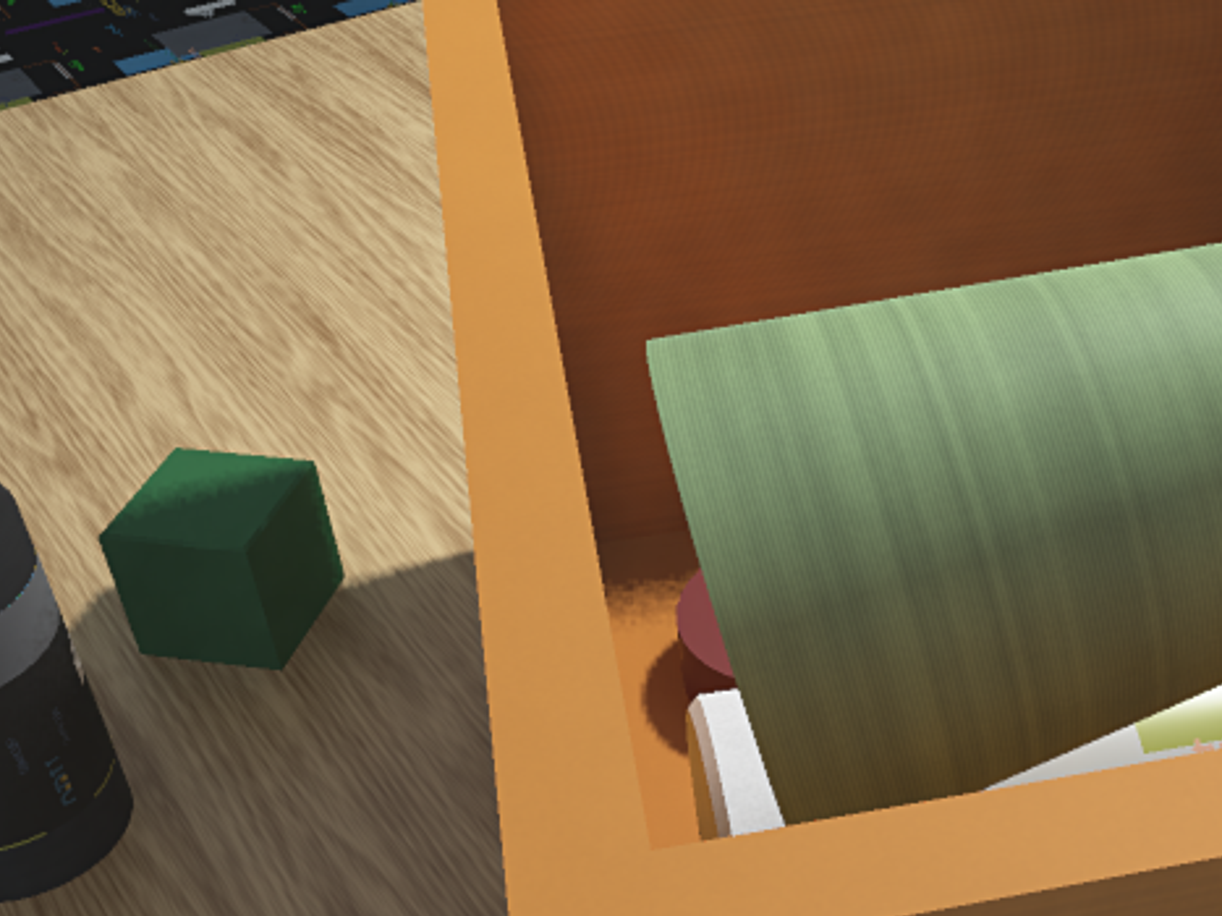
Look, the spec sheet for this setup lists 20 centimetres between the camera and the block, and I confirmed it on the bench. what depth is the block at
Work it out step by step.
Distance from the camera = 20.0 cm (your figure)
There's nothing to calculate: the depth is 20.0 cm.
